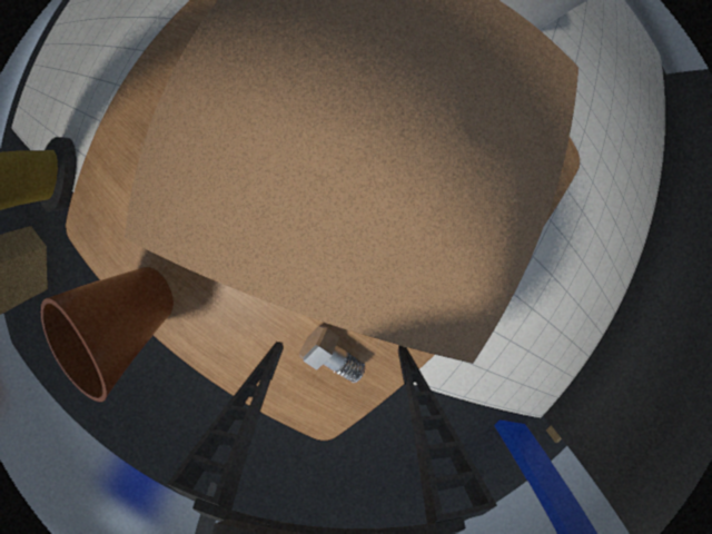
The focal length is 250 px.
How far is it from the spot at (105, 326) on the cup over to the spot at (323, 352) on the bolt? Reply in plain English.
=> About 15.3 centimetres, straight-line.
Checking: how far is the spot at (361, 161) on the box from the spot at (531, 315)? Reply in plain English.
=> I get 23.9 centimetres.
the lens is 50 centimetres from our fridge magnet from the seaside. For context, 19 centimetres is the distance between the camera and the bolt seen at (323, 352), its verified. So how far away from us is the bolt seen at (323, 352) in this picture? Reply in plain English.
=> It's 19 centimetres away.
